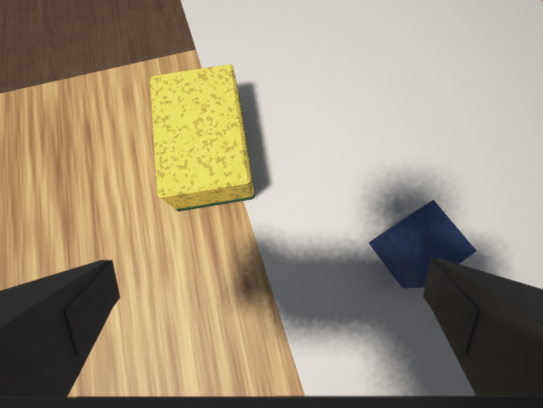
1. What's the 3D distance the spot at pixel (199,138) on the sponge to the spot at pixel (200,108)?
Straight line: 0.023 m.
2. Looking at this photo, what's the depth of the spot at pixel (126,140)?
0.259 m or so.
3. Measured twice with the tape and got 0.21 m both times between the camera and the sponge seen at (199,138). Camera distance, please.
0.21 m.
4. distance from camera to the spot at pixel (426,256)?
It's 0.184 m away.
